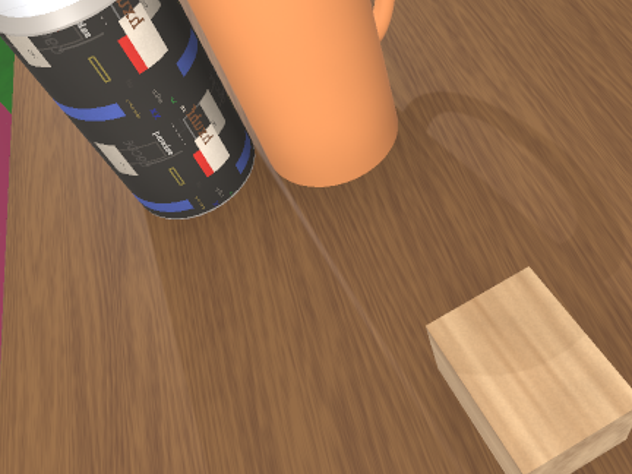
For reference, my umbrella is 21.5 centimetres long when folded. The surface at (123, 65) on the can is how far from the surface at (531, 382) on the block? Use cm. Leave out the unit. 18.5
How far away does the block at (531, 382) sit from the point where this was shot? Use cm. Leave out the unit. 19
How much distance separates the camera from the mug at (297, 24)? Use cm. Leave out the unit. 23.1
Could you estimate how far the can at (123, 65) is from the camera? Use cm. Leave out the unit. 24.1
